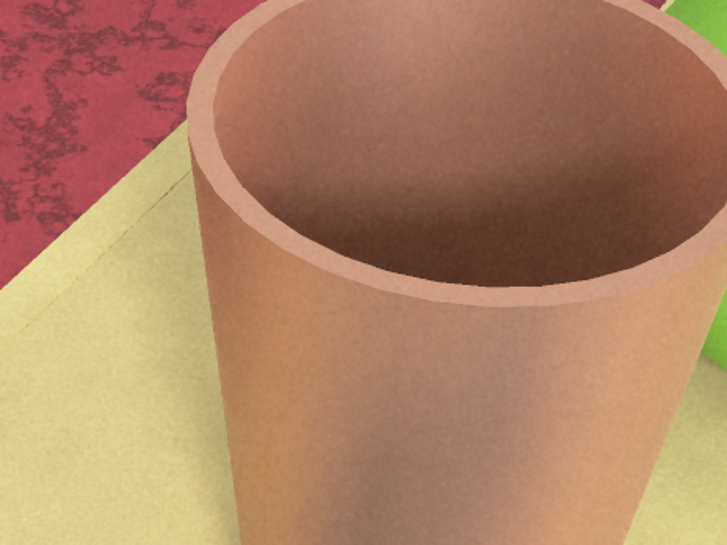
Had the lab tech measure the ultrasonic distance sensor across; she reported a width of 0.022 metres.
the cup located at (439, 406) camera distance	0.207 metres
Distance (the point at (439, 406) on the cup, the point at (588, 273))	0.057 metres
